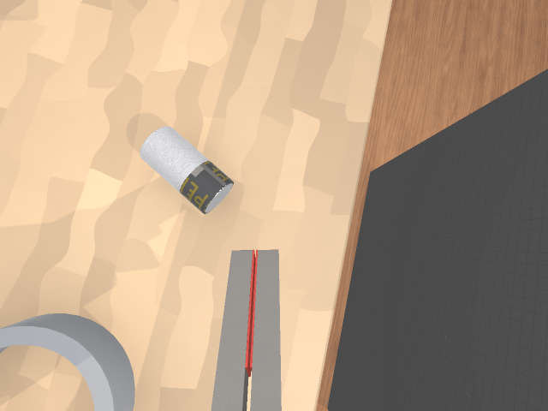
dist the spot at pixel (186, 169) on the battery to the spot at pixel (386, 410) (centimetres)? 80.3 cm
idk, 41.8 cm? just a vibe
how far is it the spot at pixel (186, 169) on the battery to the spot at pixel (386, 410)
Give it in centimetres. 80.3 cm
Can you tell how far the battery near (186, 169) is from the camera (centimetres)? 14.9 cm
